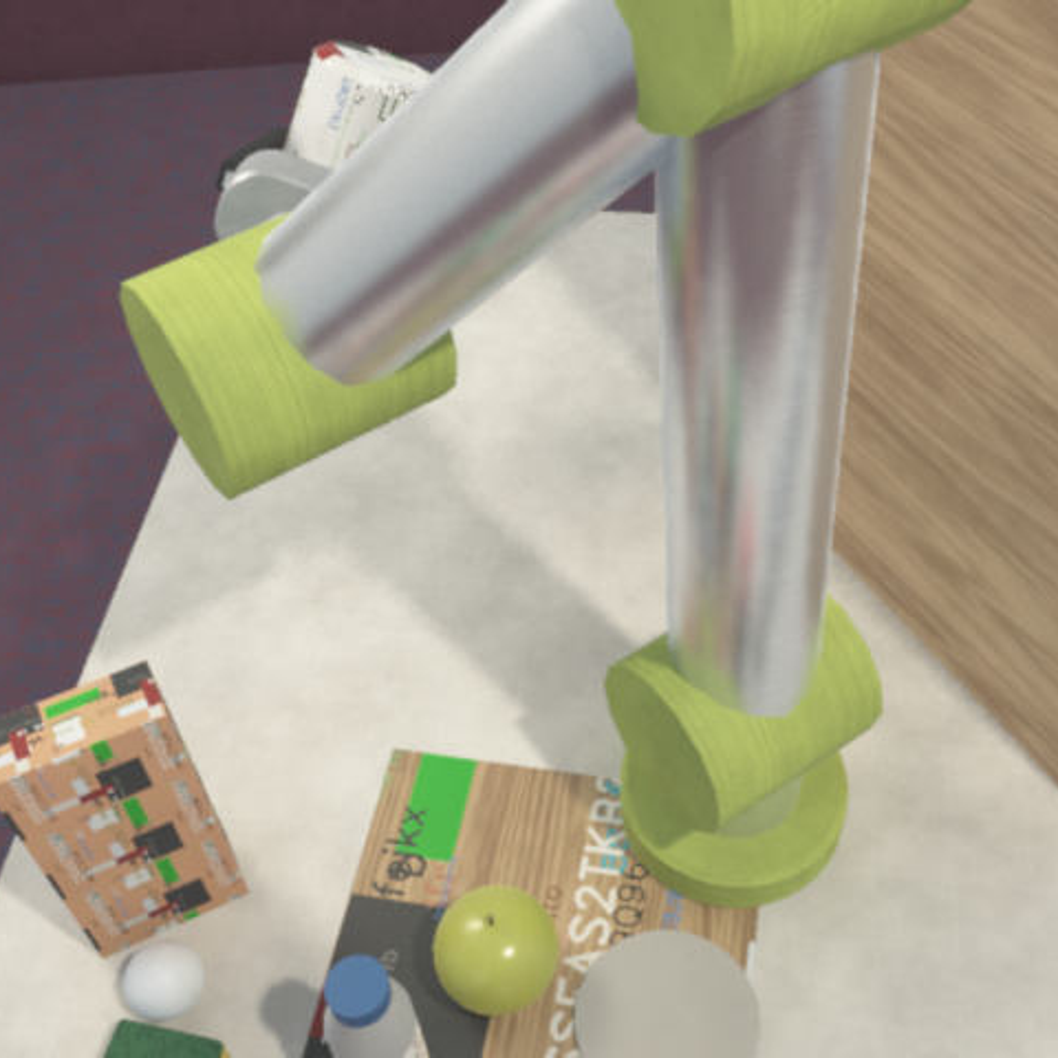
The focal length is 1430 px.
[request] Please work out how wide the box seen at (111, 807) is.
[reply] Roughly 0.09 m
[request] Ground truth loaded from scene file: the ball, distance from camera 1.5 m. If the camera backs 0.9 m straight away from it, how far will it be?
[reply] 2.4 m
